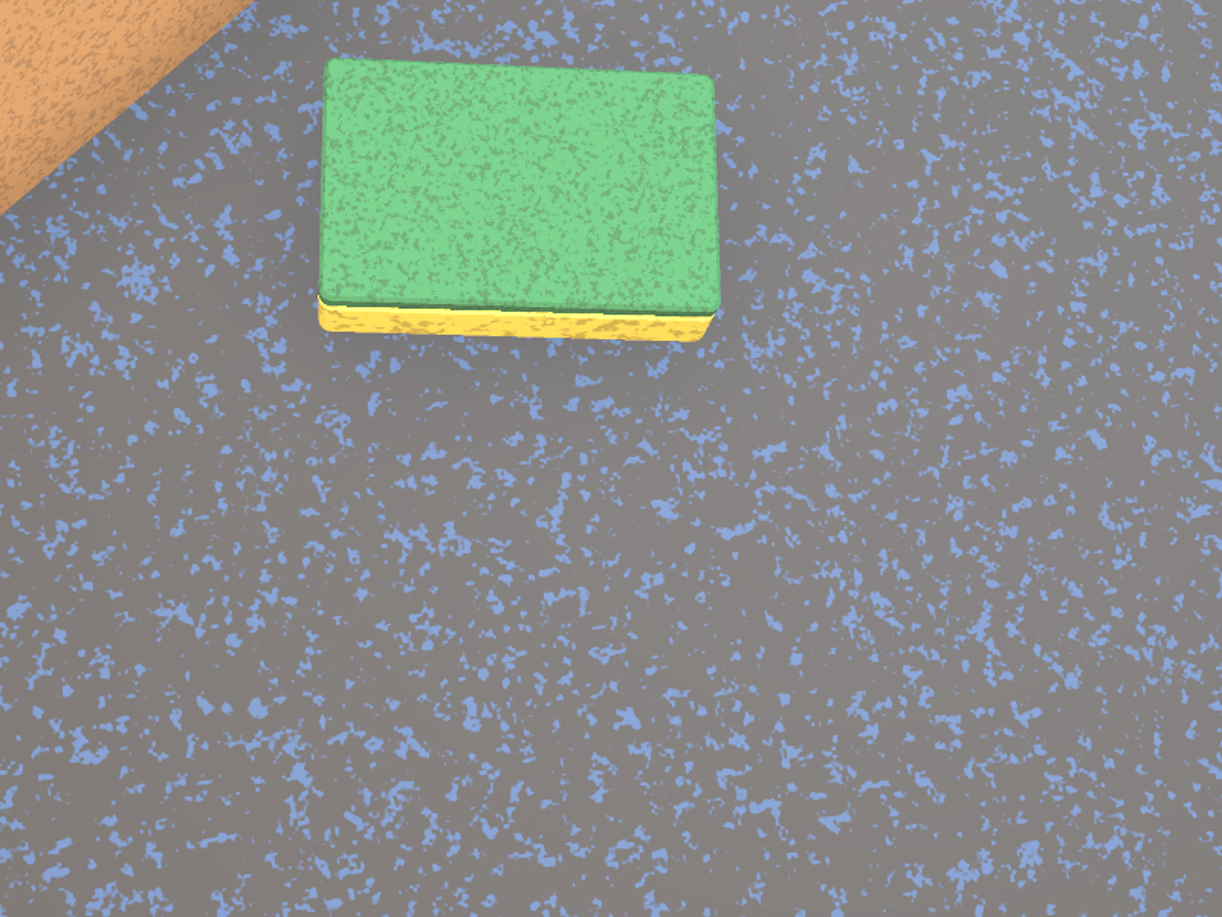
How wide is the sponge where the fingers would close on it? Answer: 6.7 cm.
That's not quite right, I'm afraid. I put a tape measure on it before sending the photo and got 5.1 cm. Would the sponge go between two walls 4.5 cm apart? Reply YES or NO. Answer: NO.
